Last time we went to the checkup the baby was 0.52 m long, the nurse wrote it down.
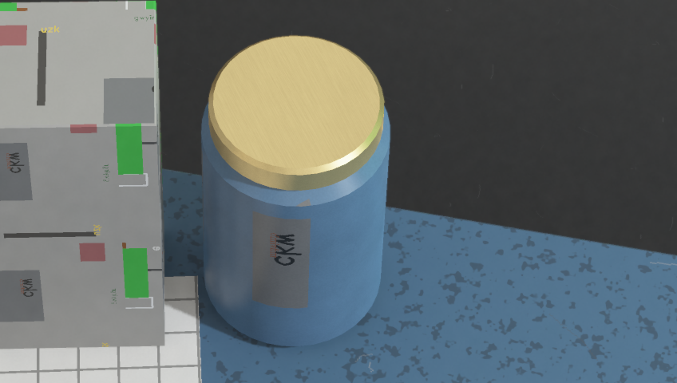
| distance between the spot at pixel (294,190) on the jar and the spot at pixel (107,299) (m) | 0.11 |
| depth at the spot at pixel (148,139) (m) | 1.22 |
